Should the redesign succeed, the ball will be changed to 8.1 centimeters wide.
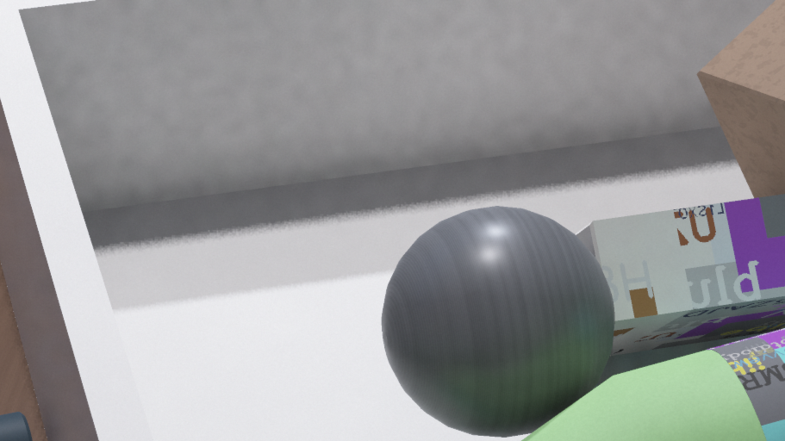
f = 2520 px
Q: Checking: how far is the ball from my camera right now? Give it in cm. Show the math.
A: True size ≈ 5.5 cm
Opposite edges: (402, 386), (590, 253)
Size in pixels = √((590 - 402)² + (386 - 253)²) = 230 px
Distance from the camera = focal length · true size / size in pixels = 2520 · 5.5 / 230 = 60.3 cm
